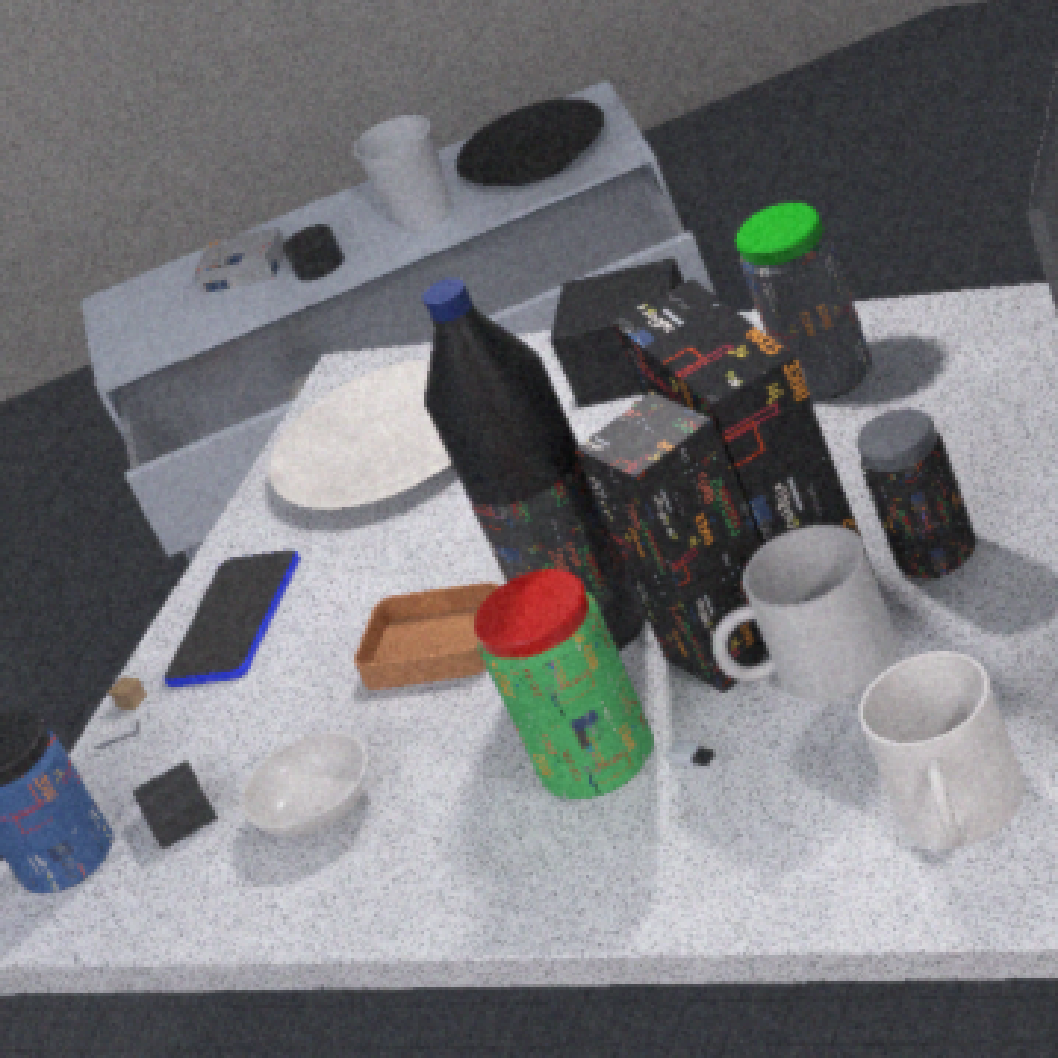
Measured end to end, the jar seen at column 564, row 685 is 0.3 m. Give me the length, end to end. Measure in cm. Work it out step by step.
Physical size = 30.0 cm (from the question)
There's nothing to calculate: the length is 30.0 cm.
